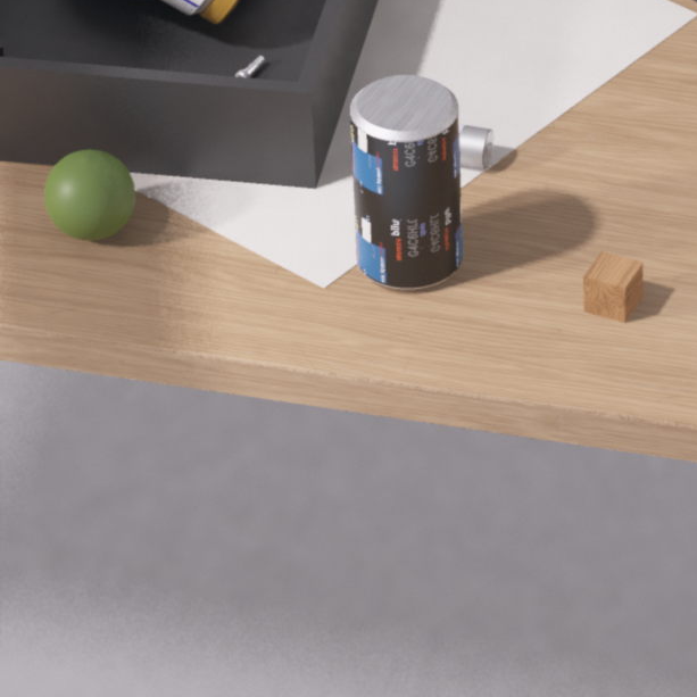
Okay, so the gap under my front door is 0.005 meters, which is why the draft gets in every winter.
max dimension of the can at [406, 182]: 0.13 meters
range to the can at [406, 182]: 2.65 meters
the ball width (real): 0.06 meters
